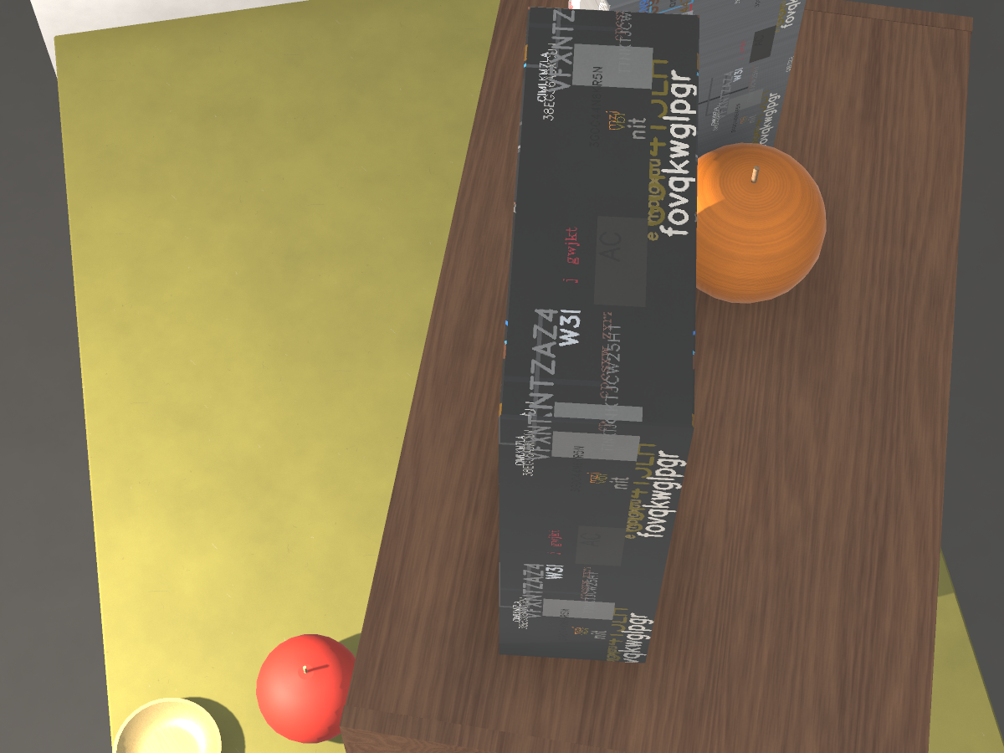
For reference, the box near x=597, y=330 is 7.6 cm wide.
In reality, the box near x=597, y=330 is 7.6 cm wide.
